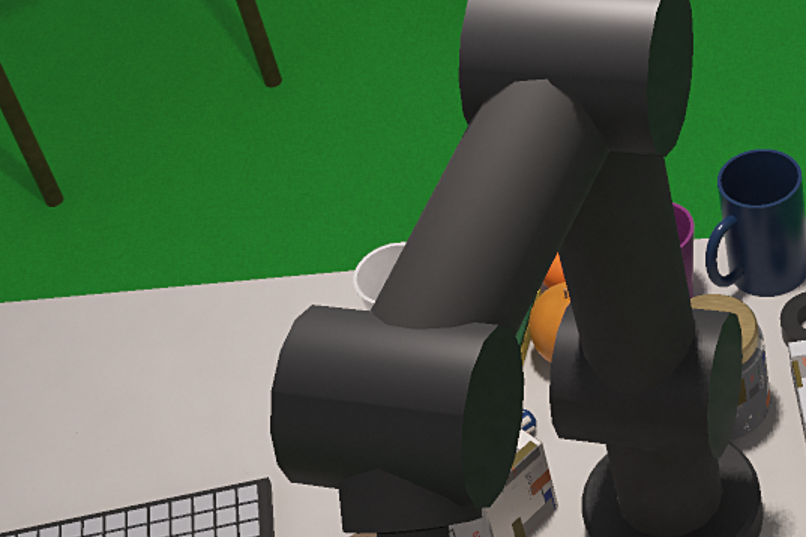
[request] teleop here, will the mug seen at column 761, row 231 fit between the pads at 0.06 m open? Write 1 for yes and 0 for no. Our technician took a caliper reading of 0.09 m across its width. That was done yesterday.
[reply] 0.
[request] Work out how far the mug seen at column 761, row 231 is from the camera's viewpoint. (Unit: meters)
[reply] 2.02
